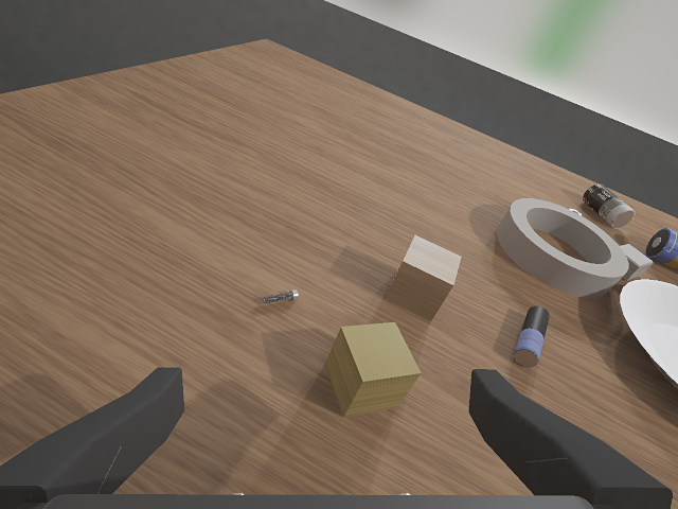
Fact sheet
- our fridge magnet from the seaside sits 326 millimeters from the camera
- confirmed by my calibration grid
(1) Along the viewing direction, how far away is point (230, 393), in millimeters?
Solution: Maybe 199 millimeters.
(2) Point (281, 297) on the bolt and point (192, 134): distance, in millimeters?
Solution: My estimate is 200 millimeters.
